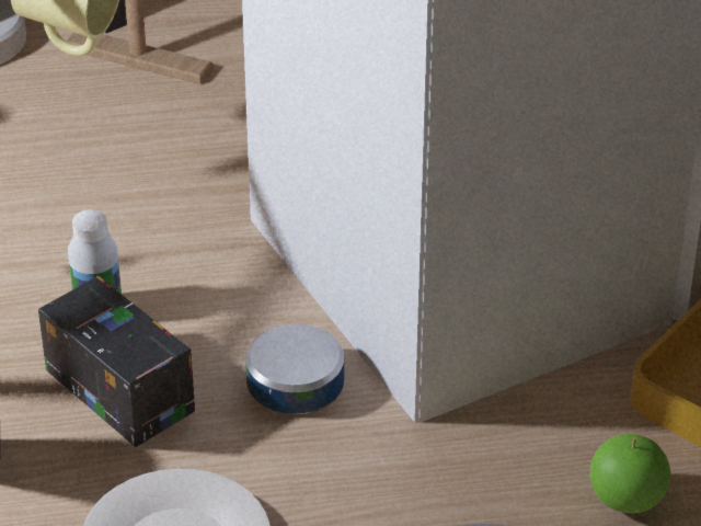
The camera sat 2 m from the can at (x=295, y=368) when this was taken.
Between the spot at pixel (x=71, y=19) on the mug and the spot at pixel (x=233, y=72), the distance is 0.35 m.
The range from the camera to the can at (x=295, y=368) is 2 m.
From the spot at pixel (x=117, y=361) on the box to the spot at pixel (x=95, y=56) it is 0.63 m.
